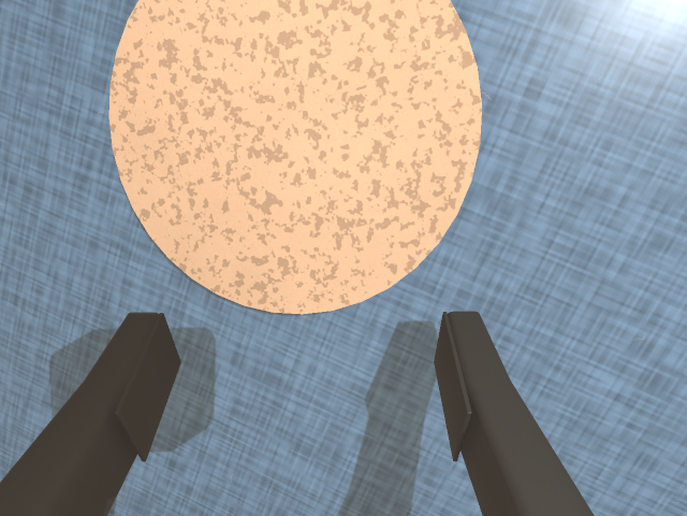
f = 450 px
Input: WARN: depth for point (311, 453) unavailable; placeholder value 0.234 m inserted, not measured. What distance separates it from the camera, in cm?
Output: 14.4 centimetres
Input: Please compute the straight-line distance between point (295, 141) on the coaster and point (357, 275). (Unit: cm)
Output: 4 centimetres
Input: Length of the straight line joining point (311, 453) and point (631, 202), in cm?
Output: 11.6 centimetres
